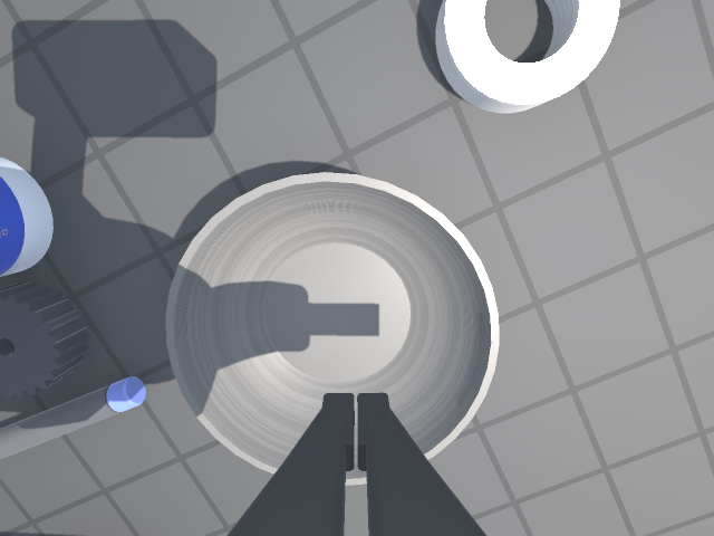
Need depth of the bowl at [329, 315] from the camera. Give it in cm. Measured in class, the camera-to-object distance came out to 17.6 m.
Roughly 17.6 centimetres. The 17.6 m figure must have the wrong number or unit.
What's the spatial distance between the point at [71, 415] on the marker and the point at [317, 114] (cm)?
17.6 centimetres
